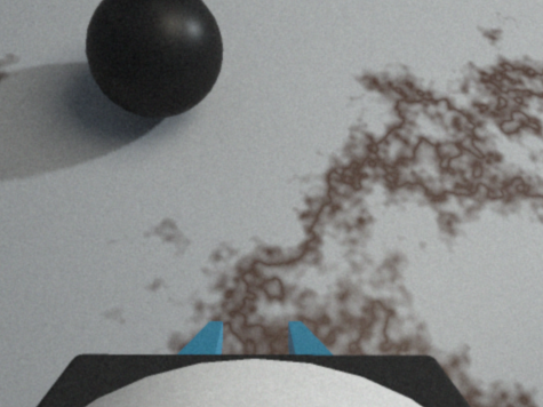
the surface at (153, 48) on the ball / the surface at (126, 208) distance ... 0.066m
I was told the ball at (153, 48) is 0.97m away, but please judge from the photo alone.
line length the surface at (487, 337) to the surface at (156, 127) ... 0.164m
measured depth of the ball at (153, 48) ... 0.211m
